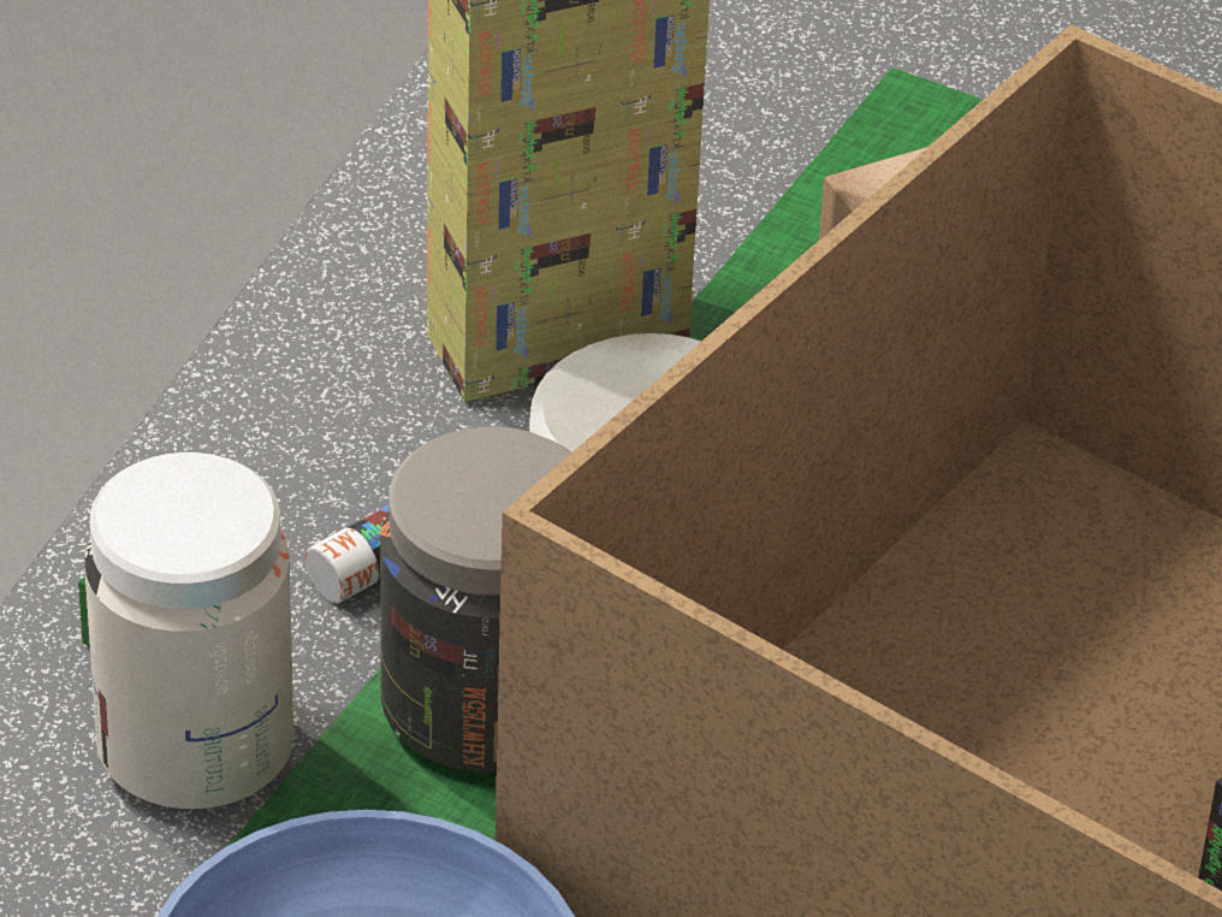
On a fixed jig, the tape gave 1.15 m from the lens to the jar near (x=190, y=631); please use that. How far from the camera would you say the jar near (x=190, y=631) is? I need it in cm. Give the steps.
Depth = 115.0 cm (from the question)
So the depth is 115.0 cm.
